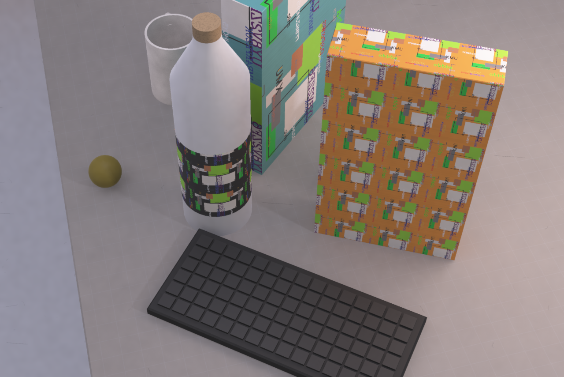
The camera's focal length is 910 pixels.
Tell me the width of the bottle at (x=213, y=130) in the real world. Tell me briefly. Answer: About 8.6 centimeters across.
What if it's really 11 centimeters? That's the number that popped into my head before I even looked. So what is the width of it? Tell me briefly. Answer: It measures about 8.6 centimeters.
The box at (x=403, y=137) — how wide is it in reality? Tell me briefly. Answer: Somewhere near 17.8 centimeters.
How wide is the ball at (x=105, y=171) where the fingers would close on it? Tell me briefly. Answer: 4.1 centimeters, roughly.
